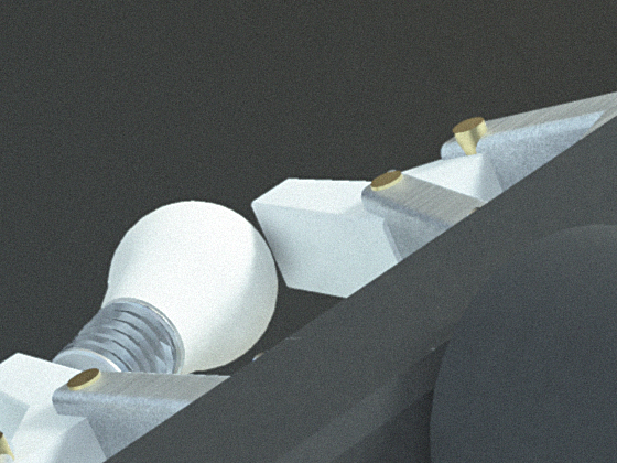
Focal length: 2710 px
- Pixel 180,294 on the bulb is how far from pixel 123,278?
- 9 mm.
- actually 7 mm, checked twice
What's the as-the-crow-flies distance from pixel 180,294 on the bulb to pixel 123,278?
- 7 mm.
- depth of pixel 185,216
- 298 mm.
